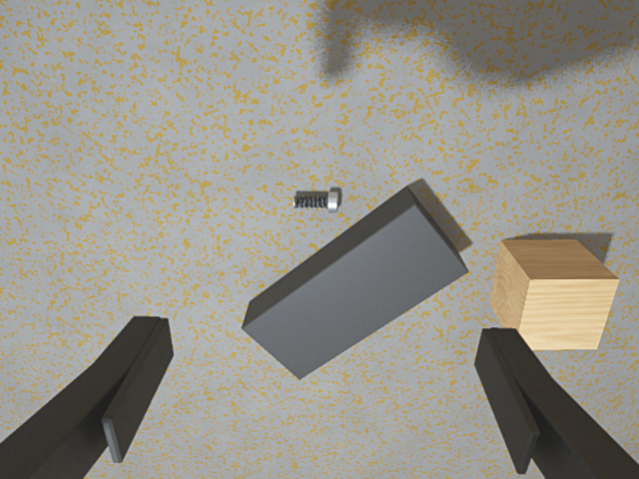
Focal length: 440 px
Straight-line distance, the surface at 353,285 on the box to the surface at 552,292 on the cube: 13.1 cm.
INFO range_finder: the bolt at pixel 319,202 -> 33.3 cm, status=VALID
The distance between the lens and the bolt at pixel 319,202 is 33.3 cm.
